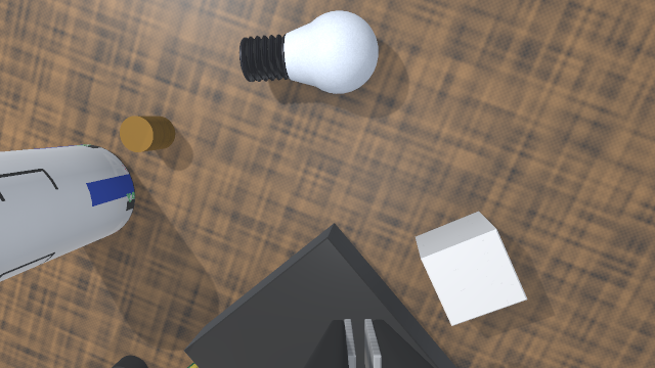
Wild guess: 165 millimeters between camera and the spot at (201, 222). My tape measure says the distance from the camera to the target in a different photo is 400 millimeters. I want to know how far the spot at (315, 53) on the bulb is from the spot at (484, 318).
198 millimeters
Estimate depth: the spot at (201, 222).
280 millimeters
